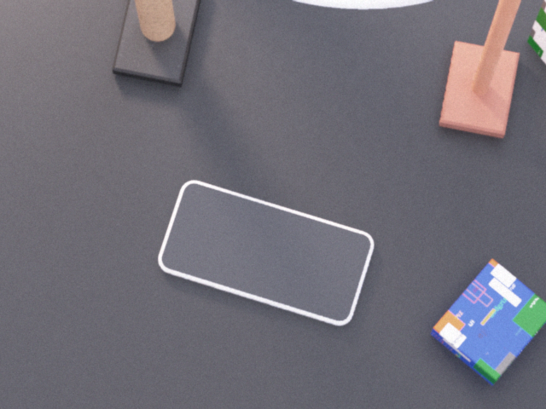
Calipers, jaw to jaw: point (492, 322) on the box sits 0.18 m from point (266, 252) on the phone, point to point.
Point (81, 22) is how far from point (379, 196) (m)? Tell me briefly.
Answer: Straight-line distance, point (379, 196) to point (81, 22): 0.27 m.
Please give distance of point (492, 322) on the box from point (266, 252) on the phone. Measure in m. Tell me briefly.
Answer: Straight-line distance, point (492, 322) on the box to point (266, 252) on the phone: 0.18 m.
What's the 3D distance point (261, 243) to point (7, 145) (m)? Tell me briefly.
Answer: A string stretched from point (261, 243) to point (7, 145) would measure 0.21 m.
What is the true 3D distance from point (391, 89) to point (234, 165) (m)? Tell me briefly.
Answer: Going straight from point (391, 89) to point (234, 165) covers 0.14 m.
